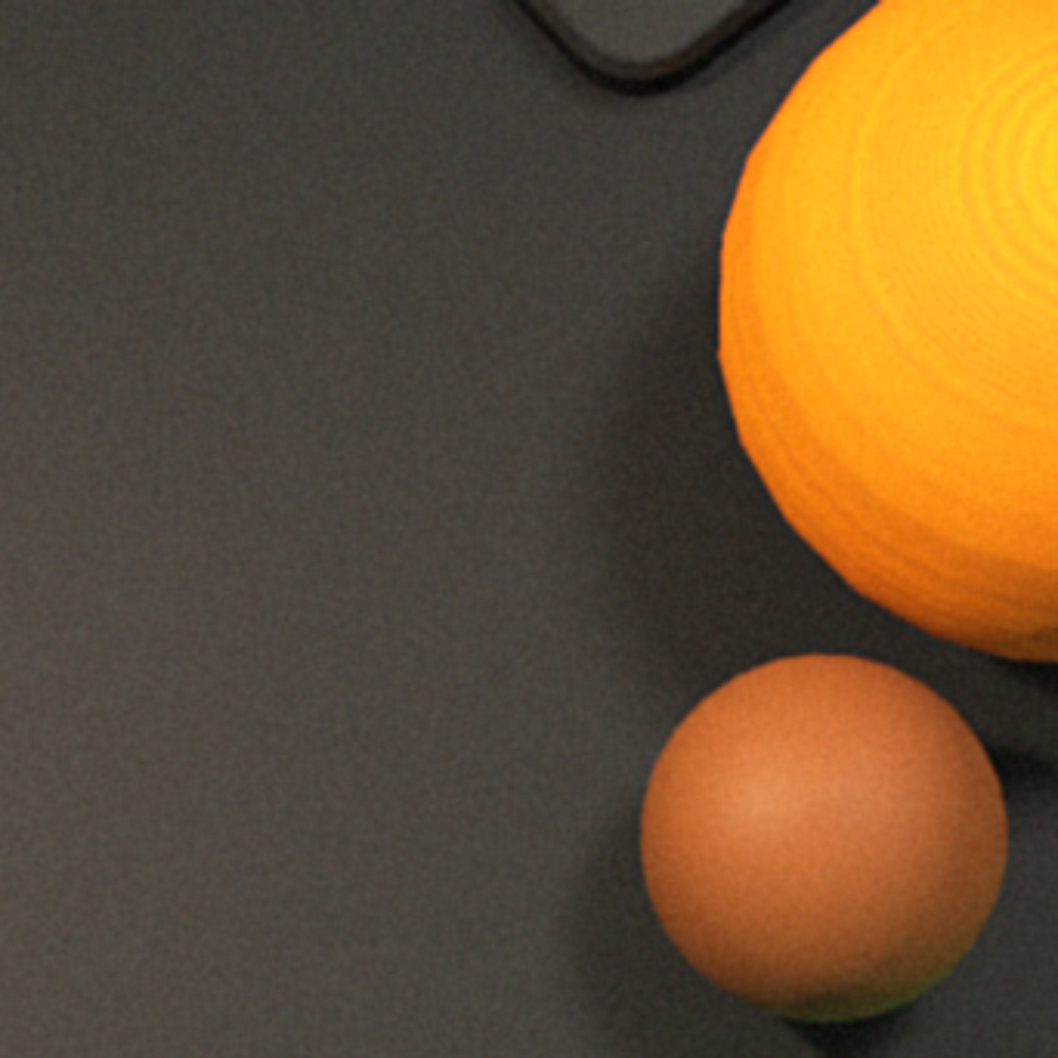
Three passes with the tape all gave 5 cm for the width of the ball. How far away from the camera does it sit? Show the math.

Real size: about 5.0 cm (given)
Edge pixels: (641, 838), (1003, 838)
Size in pixels = 1003 - 641 = 362 px
Focal length: about 3390 px
Depth = focal length * real size / size in pixels = 3390 * 5.0 / 362 = 46.8 cm
